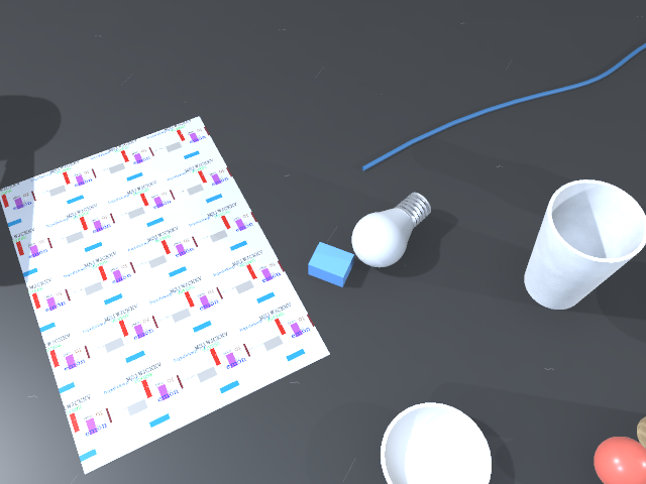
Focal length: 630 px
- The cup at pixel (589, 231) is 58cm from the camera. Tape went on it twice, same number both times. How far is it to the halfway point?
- 29cm
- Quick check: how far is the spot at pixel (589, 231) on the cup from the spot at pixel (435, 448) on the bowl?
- 24cm
